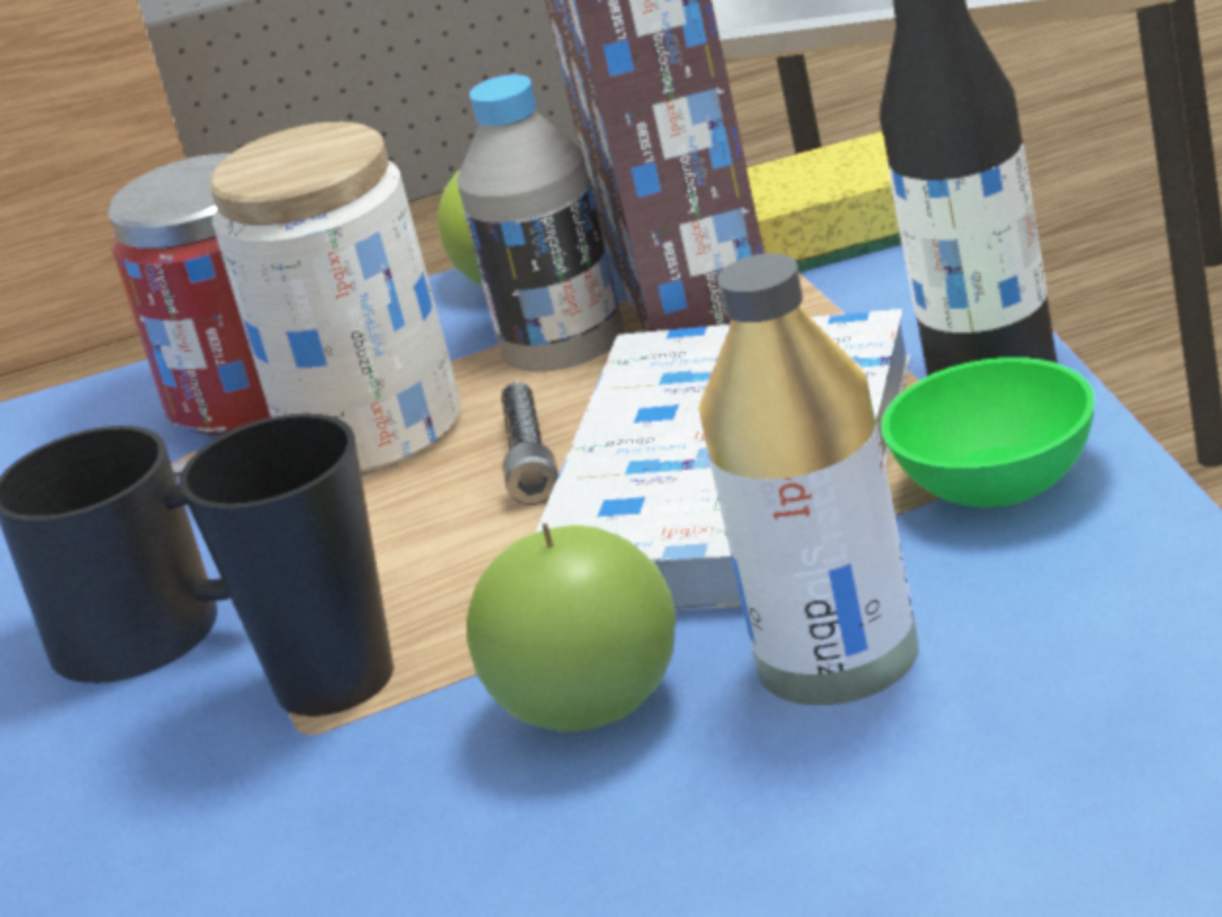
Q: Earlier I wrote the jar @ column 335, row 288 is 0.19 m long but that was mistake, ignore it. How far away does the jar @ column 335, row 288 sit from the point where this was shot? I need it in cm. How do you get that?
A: Real size ≈ 16.5 cm
Opposite edges: (287, 131), (383, 469)
Size in pixels = sqrt((383 - 287)^2 + (469 - 131)^2) = 351 px
Focal length ≈ 2770 px
Depth = focal length * real size / size in pixels = 2770 * 16.5 / 351 = 130.2 cm
